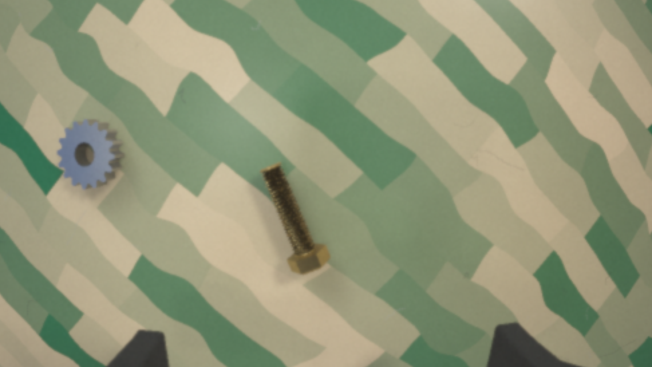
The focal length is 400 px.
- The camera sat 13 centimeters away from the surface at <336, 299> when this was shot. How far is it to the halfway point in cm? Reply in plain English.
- That comes to 6.5 centimeters.
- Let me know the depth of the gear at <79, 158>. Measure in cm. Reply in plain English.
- It's 11.5 centimeters away.
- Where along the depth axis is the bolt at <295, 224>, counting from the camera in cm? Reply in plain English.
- 11.8 centimeters from the camera.
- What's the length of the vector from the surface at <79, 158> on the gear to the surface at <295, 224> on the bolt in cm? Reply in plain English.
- Straight line: 7.4 centimeters.
